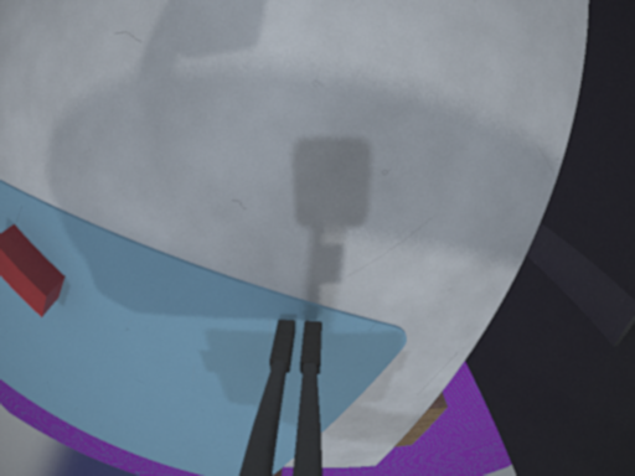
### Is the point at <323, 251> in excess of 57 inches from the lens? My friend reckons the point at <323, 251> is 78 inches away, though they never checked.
no

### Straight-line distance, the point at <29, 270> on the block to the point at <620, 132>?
roughly 21.2 inches

